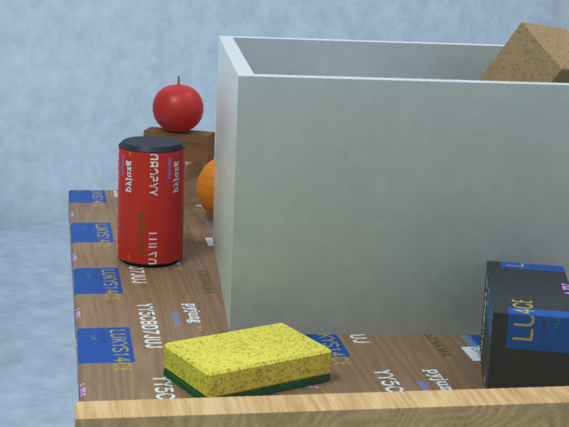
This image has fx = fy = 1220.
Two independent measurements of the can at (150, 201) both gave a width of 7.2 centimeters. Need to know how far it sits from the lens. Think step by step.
Physical span = 7.2 cm (as stated)
Endpoints: (117, 201), (183, 202)
Span in pixels = √((183 - 117)² + (202 - 201)²) = 66 px
Distance = focal length · physical span / span in pixels = 1220 · 7.2 / 66 = 133.1 cm
